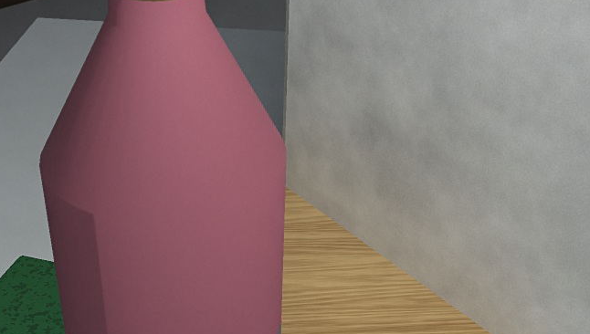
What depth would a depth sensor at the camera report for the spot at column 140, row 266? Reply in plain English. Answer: About 11.1 inches from the camera.
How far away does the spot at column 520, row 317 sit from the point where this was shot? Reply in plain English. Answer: I'd estimate 21.3 inches.
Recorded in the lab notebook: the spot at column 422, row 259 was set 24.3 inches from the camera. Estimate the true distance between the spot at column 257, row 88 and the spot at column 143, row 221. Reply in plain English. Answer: Straight line: 24.6 inches.
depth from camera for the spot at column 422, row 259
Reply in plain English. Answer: That's given as 24.3 inches.
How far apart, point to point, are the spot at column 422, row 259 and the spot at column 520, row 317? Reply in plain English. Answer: It comes to 3.5 inches.
